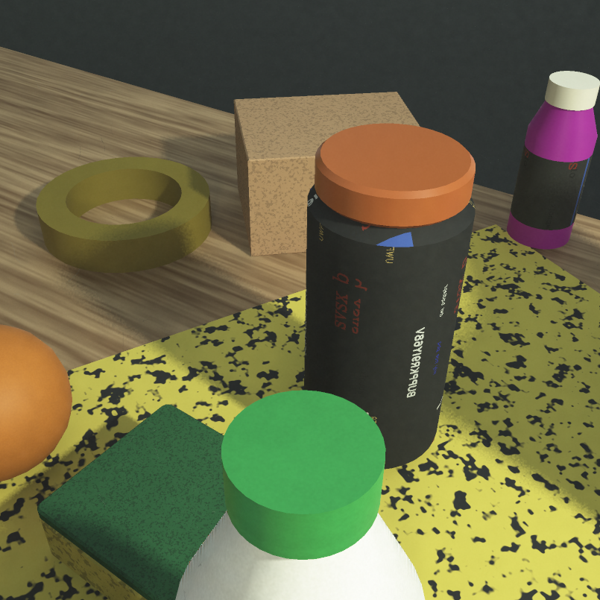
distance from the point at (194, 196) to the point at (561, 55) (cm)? about 241.9cm
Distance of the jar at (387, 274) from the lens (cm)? about 27.8cm
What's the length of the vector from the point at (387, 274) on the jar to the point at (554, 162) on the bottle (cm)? about 24cm
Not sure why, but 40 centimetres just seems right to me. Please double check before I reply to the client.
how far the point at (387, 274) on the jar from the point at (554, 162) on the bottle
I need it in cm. about 24cm
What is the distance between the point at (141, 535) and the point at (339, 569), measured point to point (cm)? about 16.5cm
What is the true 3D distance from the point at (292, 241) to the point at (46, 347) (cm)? about 19.7cm
